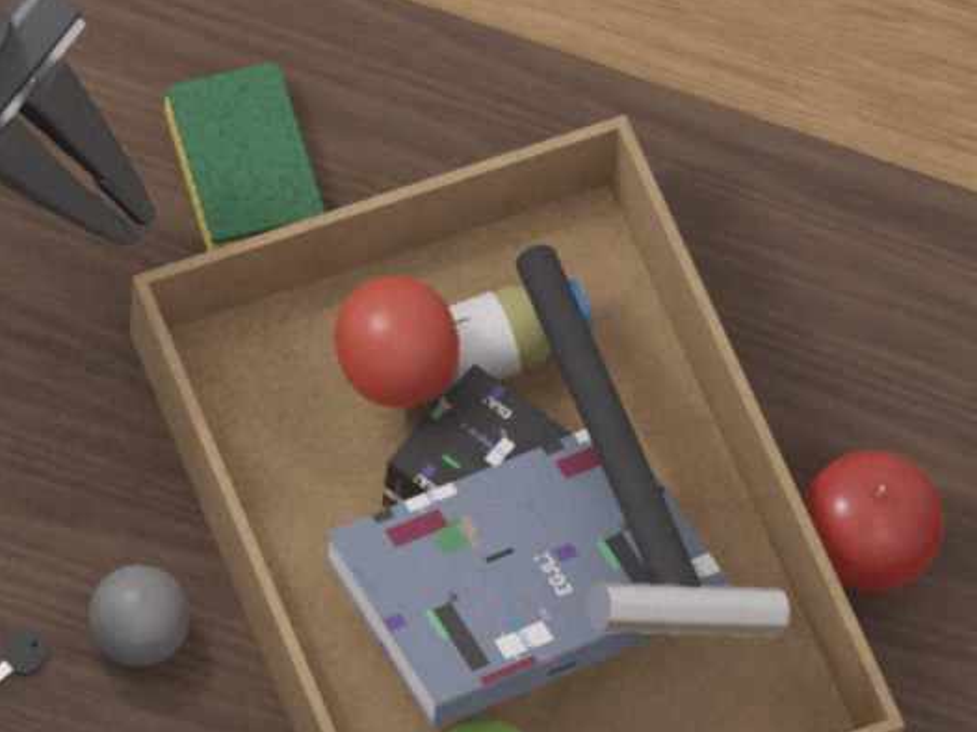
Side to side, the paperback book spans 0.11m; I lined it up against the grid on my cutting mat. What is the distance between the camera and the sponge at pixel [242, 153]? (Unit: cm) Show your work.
Physical size: about 7.1 cm
Edges: (184, 170), (300, 134)
Size in pixels = sqrt((300 - 184)^2 + (170 - 134)^2) = 121 px
Focal length: about 6710 px
Depth = focal length * physical size / size in pixels = 6710 * 7.1 / 121 = 393.7 cm
